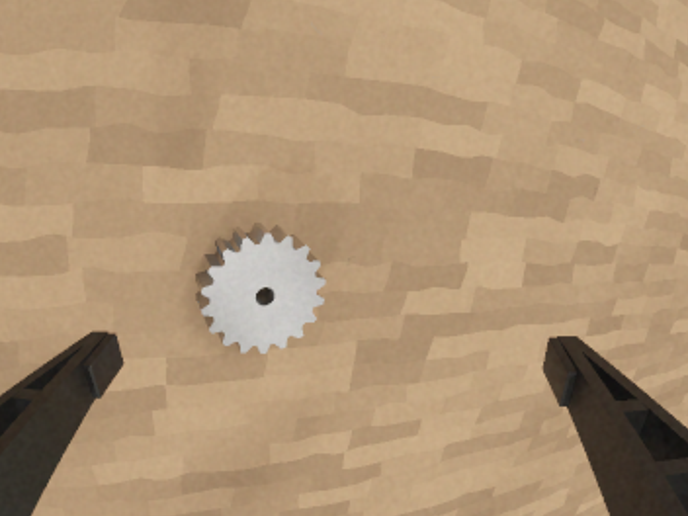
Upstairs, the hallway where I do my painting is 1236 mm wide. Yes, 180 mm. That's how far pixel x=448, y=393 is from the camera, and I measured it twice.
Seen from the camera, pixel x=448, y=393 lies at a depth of 180 mm.
